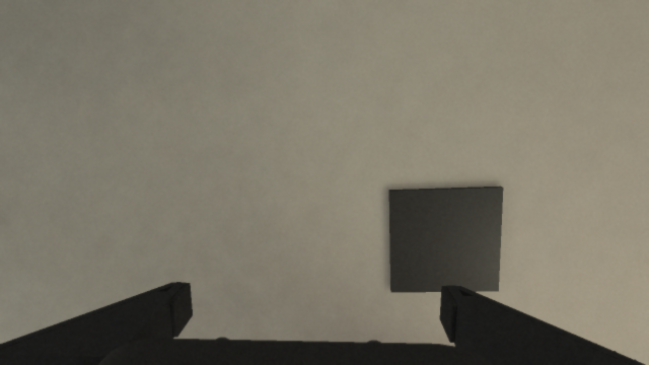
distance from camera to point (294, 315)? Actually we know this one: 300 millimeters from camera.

300 millimeters

